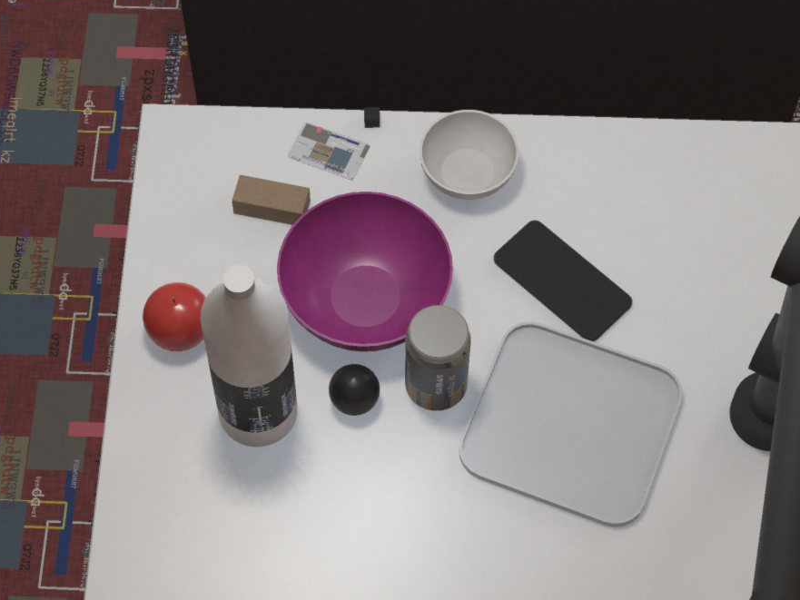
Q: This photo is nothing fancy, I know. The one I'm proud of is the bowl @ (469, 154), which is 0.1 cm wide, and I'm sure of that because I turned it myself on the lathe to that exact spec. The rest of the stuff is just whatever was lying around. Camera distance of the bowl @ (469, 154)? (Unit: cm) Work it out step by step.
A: 0.1 cm can't be right, so I'll go by the picture.
True size ≈ 11.4 cm
Opposite edges: (419, 154), (518, 154)
Apparent size = 518 − 419 = 99 px
Focal length ≈ 1940 px
Distance = focal length × true size / apparent size = 1940 × 11.4 / 99 = 223.4 cm
